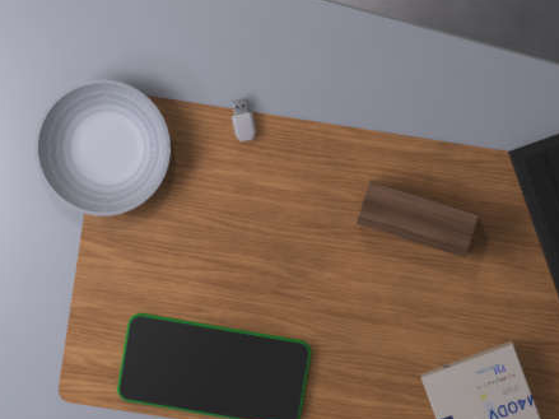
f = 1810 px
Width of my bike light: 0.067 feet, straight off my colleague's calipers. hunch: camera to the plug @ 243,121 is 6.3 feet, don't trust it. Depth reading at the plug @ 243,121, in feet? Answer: Close to 4.9 feet.
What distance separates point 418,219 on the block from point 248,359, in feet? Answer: Roughly 0.6 feet in a straight line.
